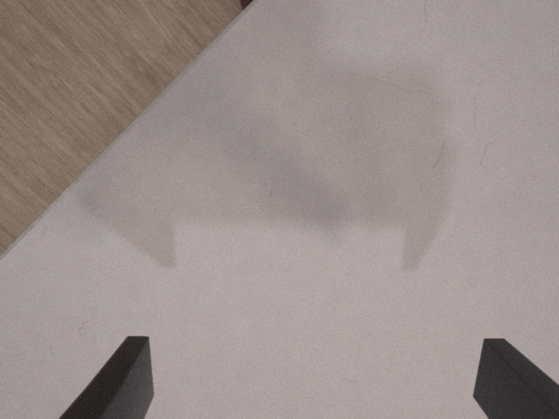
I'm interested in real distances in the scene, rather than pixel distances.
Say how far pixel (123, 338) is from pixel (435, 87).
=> 18.4 cm
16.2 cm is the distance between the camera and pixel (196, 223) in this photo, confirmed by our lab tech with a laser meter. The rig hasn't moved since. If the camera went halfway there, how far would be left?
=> 8.1 cm
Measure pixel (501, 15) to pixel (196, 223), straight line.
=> 15.2 cm
